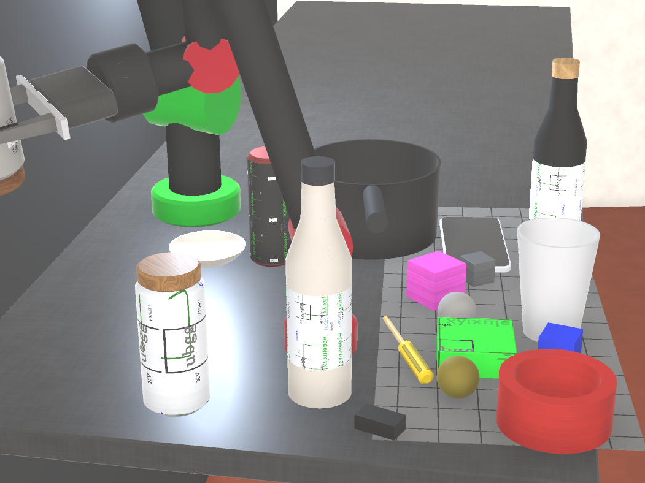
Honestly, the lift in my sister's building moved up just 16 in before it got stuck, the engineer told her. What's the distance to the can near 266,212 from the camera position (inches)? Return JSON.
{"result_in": 54.6}
